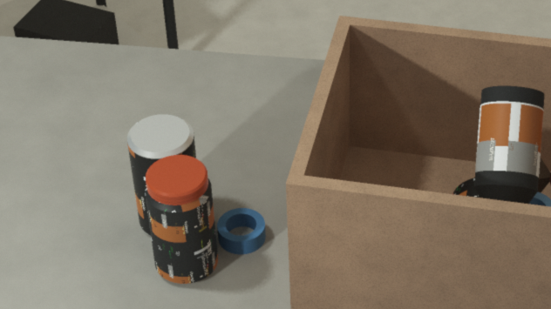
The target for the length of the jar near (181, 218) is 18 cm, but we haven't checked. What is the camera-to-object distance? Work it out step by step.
Real size ≈ 13.2 cm
Edge pixels: (174, 155), (187, 283)
Apparent size = √((187 - 174)² + (283 - 155)²) = 129 px
Focal length ≈ 1310 px
Depth = focal length · real size / apparent size = 1310 · 13.2 / 129 = 134.0 cm
